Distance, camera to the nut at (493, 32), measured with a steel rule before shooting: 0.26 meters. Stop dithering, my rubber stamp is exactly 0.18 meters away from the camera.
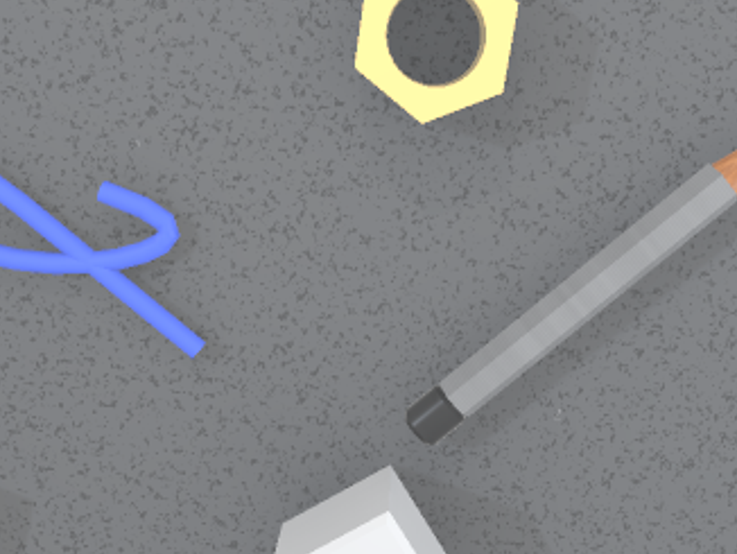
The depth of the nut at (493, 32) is 0.26 meters.
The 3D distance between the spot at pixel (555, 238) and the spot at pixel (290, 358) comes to 0.078 meters.
